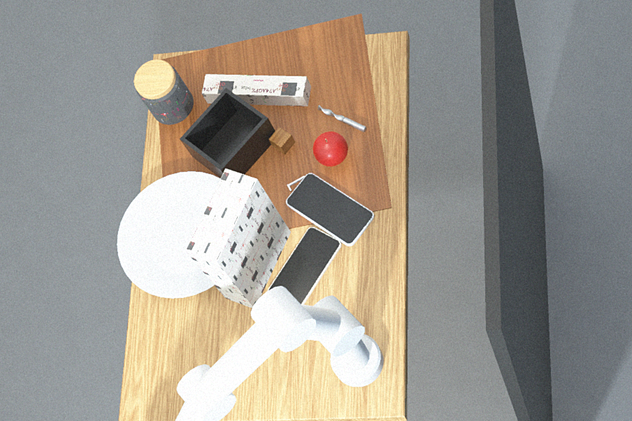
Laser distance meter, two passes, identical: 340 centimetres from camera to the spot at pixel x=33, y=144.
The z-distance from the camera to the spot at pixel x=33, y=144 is 340 centimetres.
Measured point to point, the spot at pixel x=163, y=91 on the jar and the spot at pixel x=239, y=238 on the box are 39 centimetres apart.
